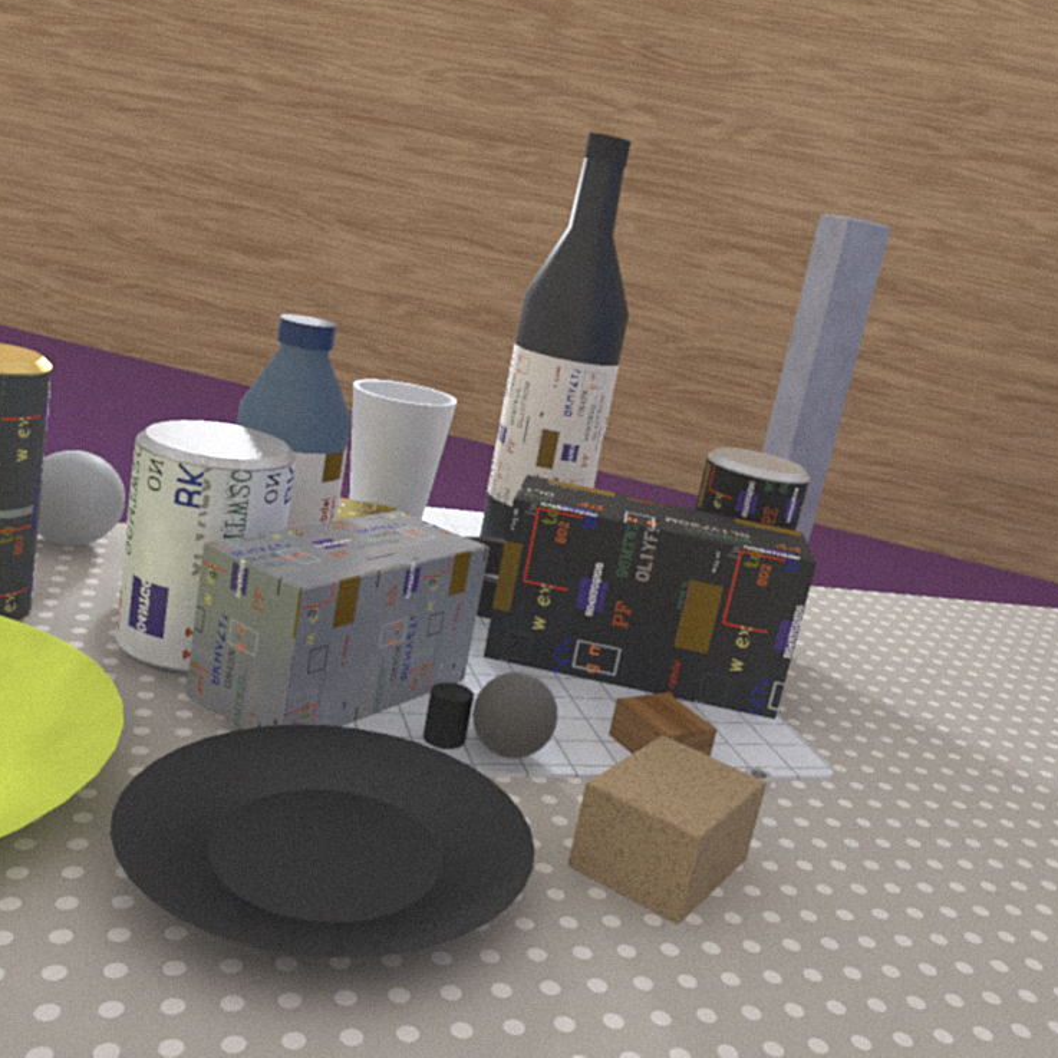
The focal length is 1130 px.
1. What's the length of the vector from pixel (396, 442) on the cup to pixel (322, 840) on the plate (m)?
0.404 m.
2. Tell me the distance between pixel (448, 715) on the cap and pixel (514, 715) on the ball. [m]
0.033 m.
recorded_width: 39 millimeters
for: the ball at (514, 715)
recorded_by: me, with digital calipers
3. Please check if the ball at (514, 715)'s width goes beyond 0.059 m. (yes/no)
No.
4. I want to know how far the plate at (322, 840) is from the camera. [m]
0.434 m.
